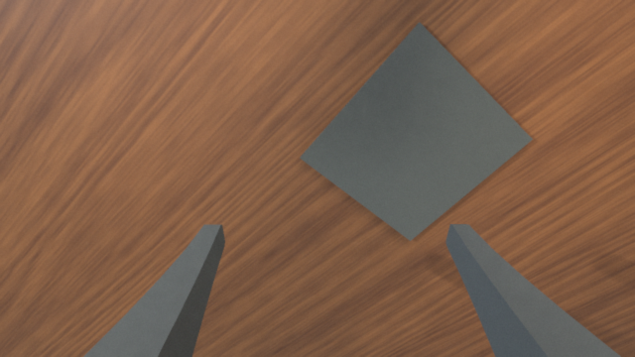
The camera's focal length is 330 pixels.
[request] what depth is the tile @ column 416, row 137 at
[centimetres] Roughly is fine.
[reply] approx. 18 cm
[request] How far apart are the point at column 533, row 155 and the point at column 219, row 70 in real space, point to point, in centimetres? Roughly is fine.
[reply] approx. 18 cm
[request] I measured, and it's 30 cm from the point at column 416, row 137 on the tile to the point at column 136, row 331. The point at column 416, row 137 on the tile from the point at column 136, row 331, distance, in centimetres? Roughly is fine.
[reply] 30 cm
